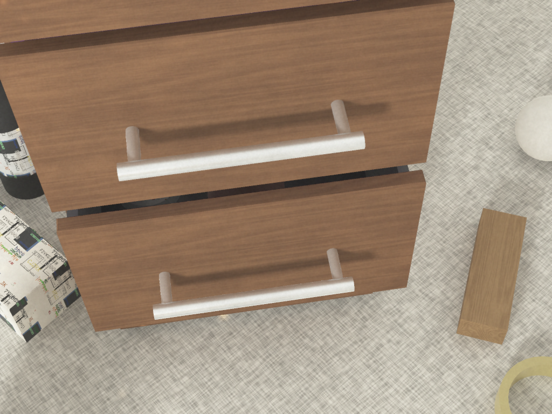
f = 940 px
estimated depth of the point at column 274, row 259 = 69.7 centimeters
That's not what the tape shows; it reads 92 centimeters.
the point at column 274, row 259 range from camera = 92 centimeters
